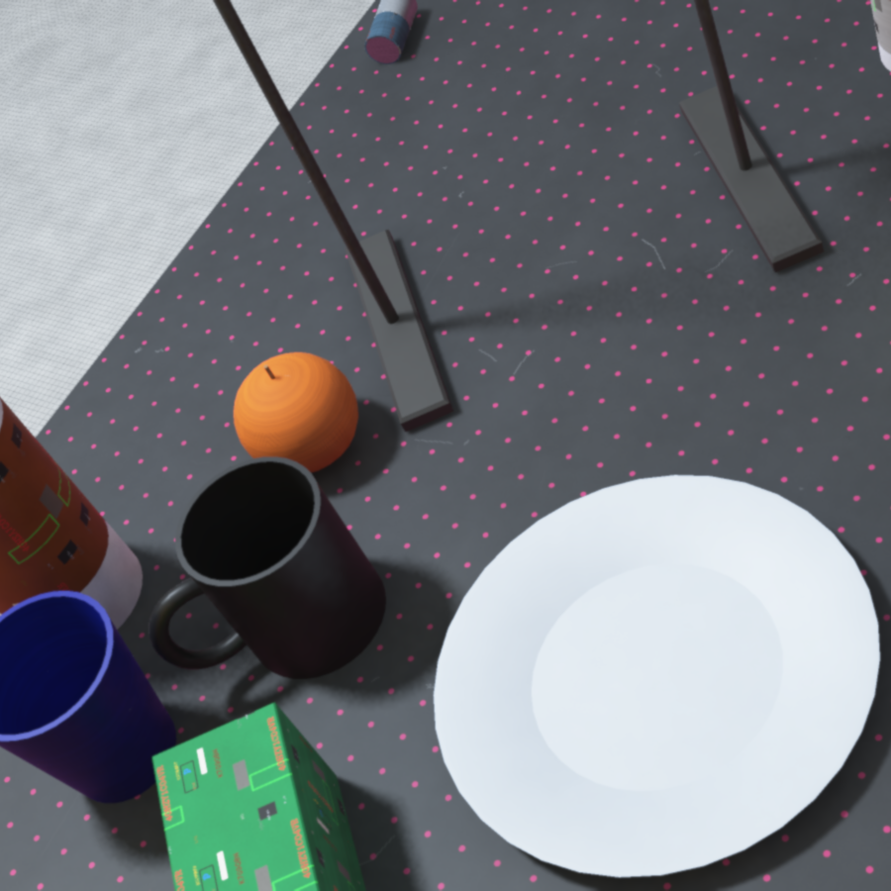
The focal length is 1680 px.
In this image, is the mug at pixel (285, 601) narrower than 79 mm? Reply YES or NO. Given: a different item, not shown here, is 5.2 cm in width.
NO.
